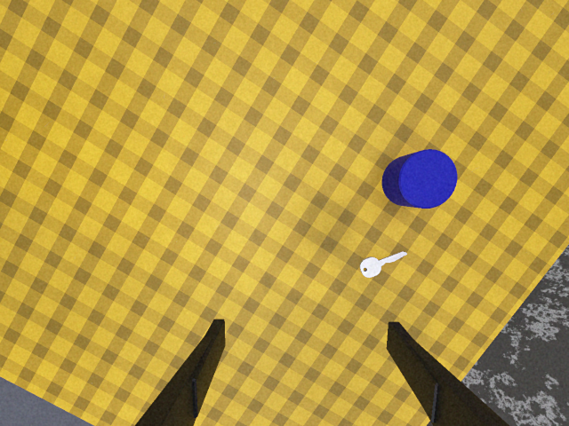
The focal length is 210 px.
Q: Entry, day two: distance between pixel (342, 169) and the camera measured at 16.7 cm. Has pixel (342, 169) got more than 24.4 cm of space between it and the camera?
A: No
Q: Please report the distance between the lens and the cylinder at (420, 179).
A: 14.2 cm
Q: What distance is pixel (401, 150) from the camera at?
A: 16.6 cm
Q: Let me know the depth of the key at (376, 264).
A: 17.3 cm
